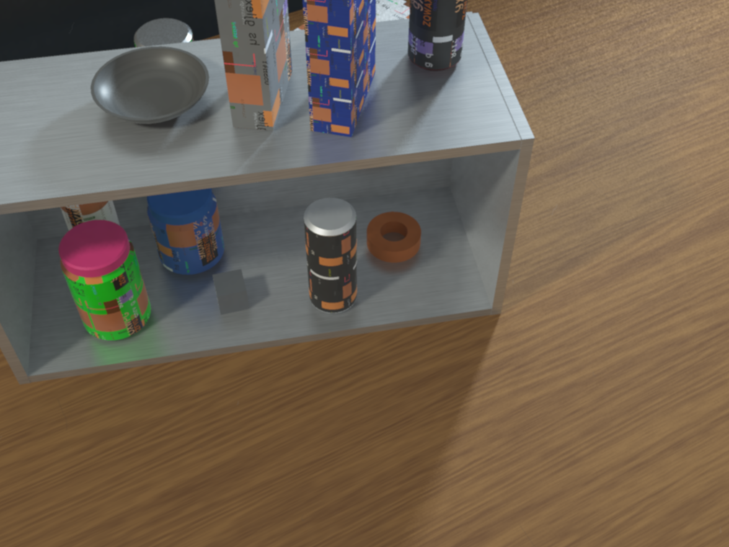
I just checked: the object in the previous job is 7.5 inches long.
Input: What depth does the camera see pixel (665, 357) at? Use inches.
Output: 38.4
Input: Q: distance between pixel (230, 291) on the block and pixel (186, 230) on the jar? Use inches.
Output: 3.2
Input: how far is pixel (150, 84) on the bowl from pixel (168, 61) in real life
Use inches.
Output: 1.2
